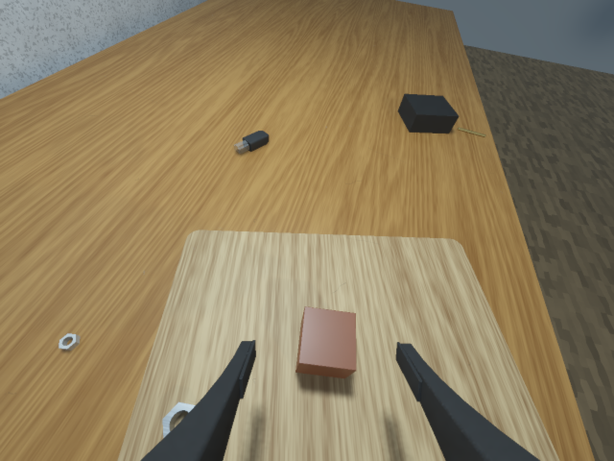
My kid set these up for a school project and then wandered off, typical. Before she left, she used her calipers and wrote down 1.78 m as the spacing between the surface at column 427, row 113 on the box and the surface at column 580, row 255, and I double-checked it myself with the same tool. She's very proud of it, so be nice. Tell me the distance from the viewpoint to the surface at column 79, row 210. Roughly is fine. About 0.25 m.
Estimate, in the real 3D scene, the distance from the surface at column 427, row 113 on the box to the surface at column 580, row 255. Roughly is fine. 1.78 m.
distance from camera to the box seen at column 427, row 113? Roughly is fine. About 0.37 m.
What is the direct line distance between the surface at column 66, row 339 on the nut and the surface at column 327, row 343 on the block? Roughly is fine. About 0.18 m.
